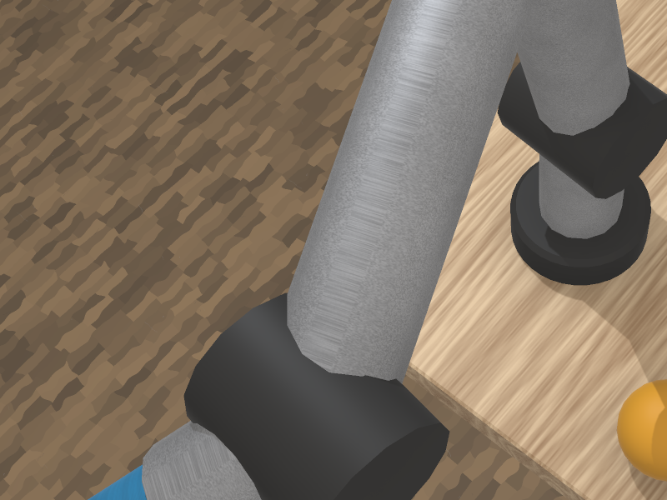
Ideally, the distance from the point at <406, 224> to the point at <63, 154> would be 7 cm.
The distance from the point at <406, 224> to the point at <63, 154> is 164 cm.
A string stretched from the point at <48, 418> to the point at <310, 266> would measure 138 cm.
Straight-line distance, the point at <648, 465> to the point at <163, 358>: 116 cm.
